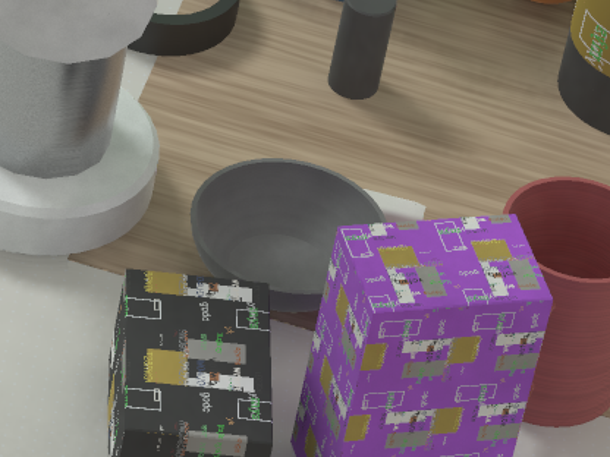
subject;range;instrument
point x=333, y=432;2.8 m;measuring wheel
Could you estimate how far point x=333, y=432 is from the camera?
The distance between the lens and point x=333, y=432 is 2.8 m.

